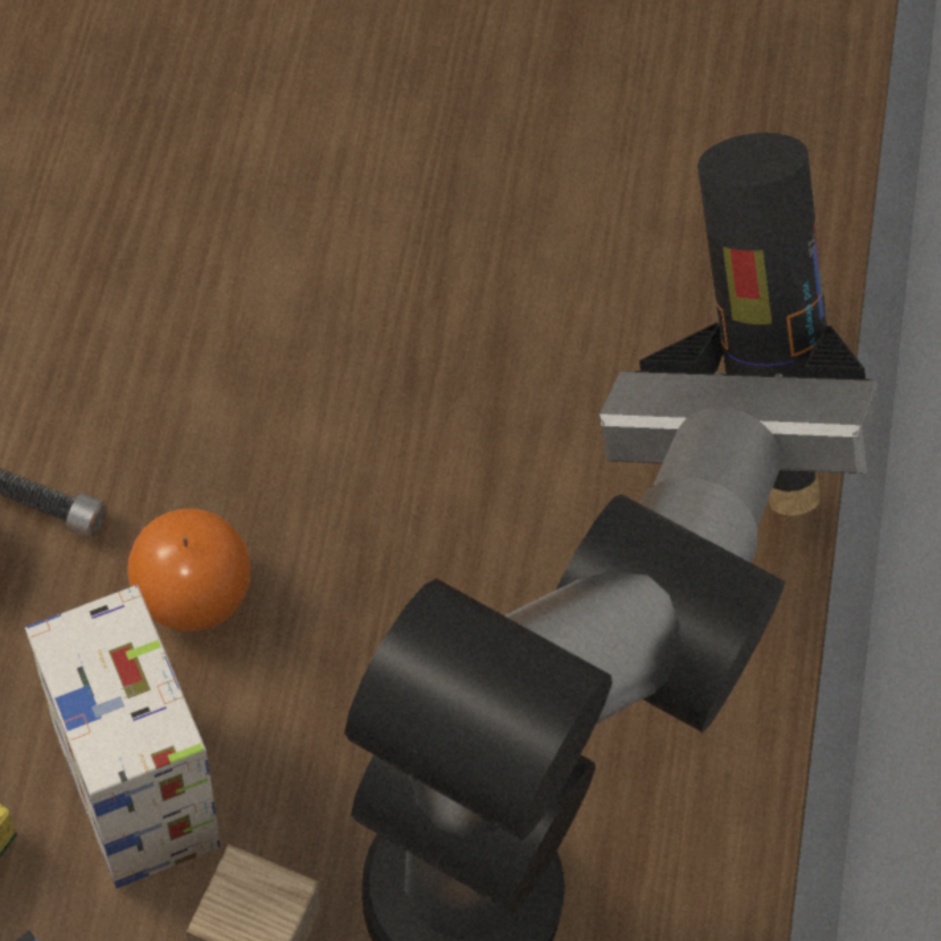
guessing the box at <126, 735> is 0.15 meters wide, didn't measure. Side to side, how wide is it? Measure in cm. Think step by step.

Depth ≈ 128.4 cm
Endpoints: (67, 759), (189, 712)
Size in the image = sqrt((189 - 67)^2 + (759 - 712)^2) = 131 px
Focal length ≈ 2500 px
True size = depth * size in the image / focal length = 128.4 * 131 / 2500 = 6.7 cm
